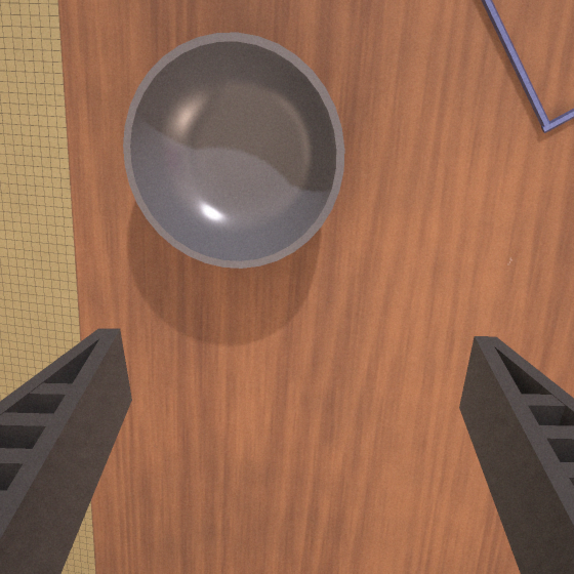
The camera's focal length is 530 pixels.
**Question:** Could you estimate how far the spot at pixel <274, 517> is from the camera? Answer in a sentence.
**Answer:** I'd estimate 28 cm.

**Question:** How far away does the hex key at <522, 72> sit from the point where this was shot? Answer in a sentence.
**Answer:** The hex key at <522, 72> sits about 20 cm away.

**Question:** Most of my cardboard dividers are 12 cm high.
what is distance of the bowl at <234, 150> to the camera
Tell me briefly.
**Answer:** 23 cm or so.

